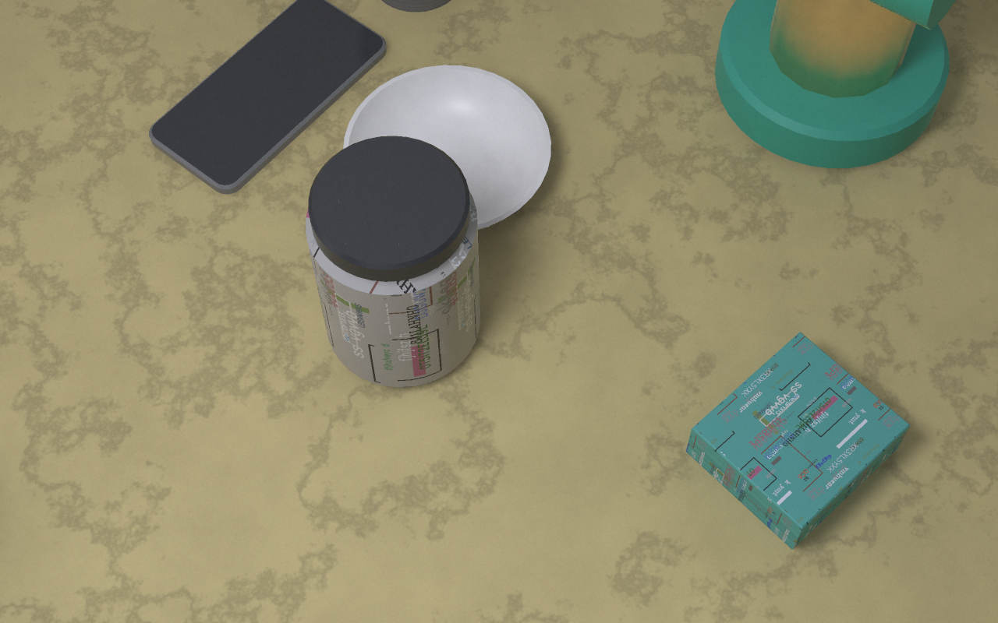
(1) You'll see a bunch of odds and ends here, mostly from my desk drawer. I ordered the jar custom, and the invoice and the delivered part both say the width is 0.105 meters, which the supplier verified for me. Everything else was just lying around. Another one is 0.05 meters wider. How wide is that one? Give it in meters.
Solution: 0.155
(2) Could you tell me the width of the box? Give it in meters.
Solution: 0.114
